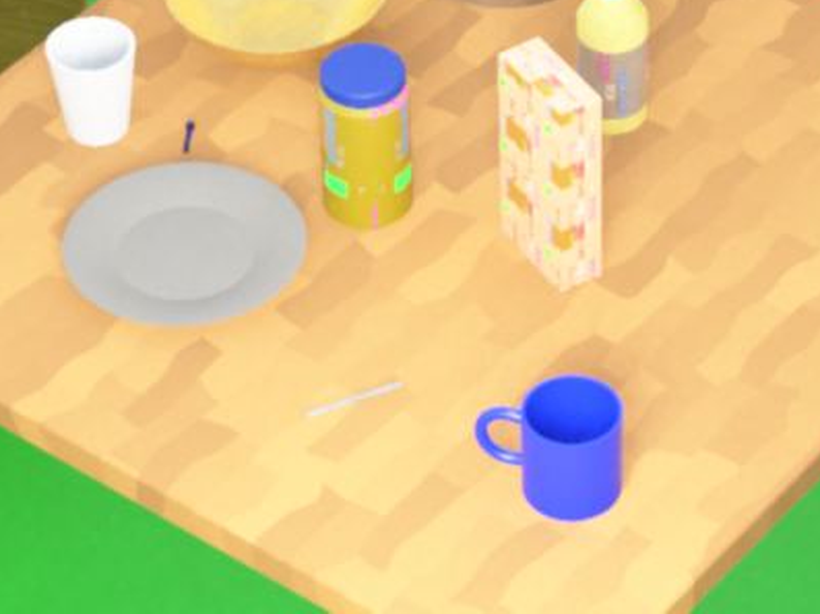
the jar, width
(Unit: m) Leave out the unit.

0.07

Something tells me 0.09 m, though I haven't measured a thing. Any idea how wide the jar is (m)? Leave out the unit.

0.07

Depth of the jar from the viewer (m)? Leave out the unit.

3.43

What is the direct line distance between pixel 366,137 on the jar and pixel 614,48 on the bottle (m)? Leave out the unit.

0.23

